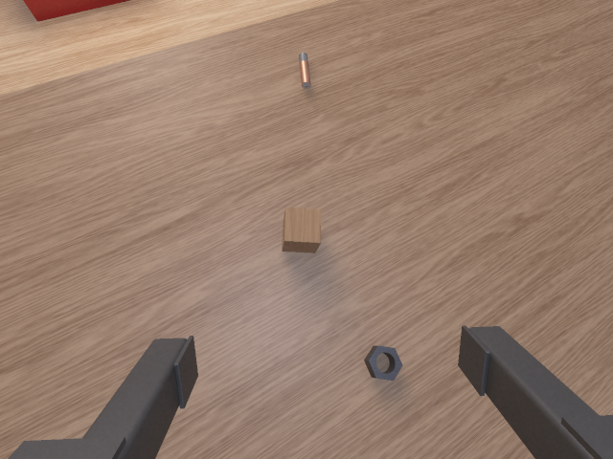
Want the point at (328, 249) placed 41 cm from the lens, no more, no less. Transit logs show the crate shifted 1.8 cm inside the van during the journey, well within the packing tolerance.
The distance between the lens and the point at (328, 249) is 32 cm.
